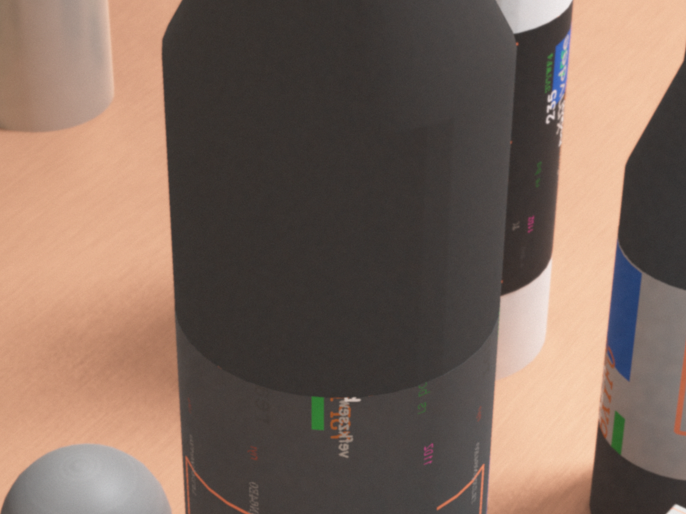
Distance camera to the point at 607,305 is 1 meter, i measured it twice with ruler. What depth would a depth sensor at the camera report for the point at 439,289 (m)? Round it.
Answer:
0.62 meters
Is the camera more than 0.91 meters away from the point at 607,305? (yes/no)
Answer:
yes
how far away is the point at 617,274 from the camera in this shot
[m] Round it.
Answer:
0.8 meters
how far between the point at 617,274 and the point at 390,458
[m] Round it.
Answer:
0.19 meters
